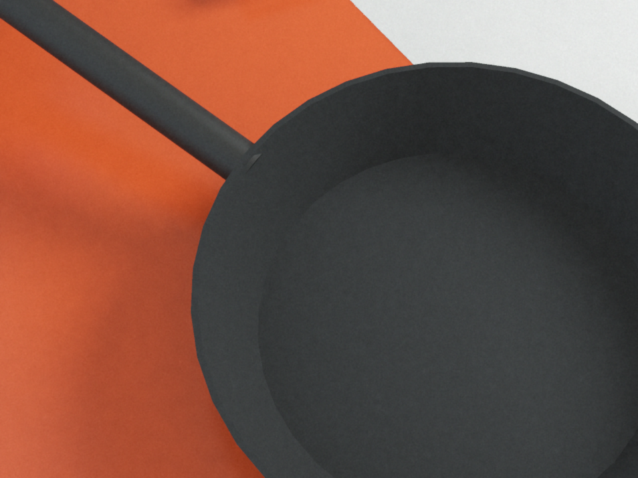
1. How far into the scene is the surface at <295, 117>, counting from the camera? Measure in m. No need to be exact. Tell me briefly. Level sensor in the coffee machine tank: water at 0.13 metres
Approximately 0.53 metres.
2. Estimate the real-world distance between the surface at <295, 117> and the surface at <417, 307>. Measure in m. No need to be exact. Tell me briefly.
~0.11 metres
